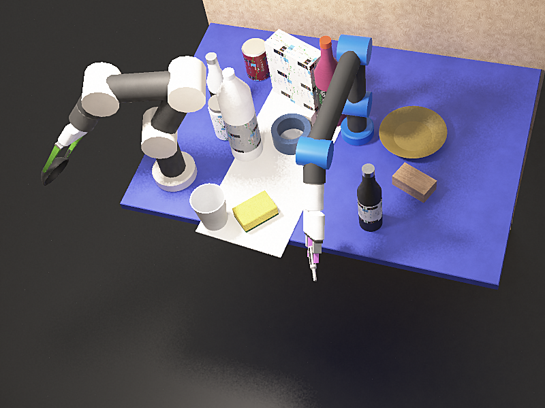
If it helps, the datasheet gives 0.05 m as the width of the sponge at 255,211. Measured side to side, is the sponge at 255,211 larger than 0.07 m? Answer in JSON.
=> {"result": false}
